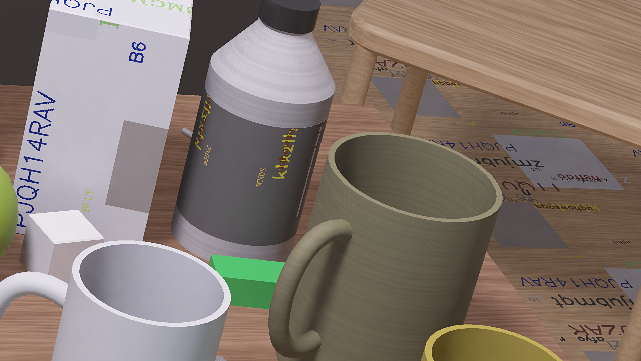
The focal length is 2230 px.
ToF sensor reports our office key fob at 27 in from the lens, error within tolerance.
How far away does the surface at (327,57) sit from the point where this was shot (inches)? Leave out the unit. 137.3
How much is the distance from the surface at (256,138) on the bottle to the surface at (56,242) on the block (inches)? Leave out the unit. 4.6
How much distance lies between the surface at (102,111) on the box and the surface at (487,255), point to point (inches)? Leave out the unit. 10.1
